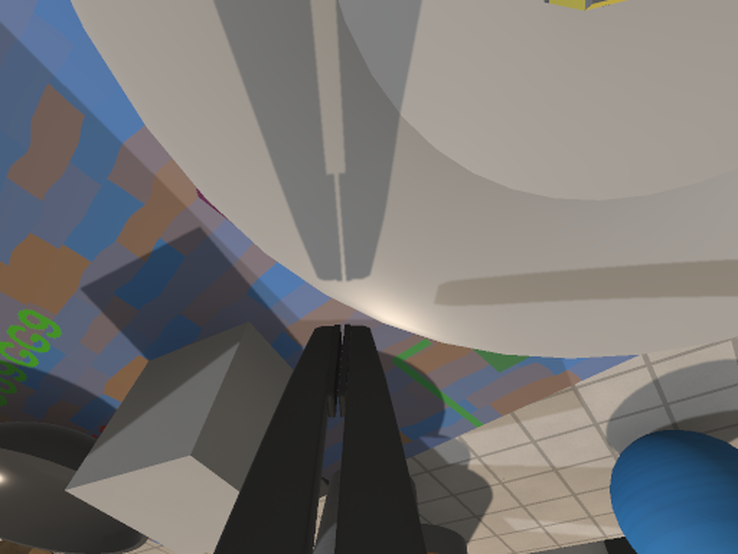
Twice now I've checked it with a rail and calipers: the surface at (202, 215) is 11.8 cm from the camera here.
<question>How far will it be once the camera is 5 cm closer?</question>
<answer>6.8 cm.</answer>
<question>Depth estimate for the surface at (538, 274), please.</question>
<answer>Roughly 11.1 cm.</answer>
